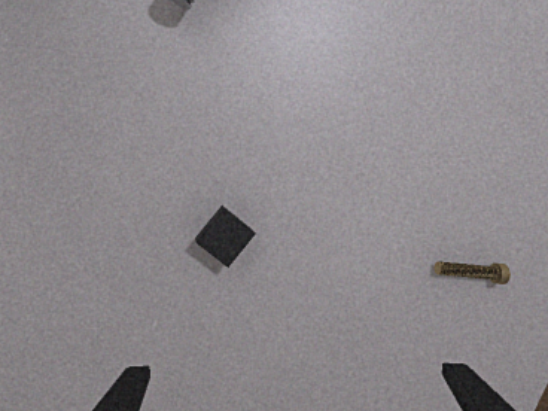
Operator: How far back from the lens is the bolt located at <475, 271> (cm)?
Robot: 28.5
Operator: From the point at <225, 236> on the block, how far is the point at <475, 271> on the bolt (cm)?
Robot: 15
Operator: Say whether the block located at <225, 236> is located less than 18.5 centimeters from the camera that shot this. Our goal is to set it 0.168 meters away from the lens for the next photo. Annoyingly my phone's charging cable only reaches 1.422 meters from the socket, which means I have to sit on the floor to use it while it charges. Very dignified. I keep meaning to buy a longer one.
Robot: no
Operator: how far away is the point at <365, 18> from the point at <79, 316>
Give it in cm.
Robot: 22.8
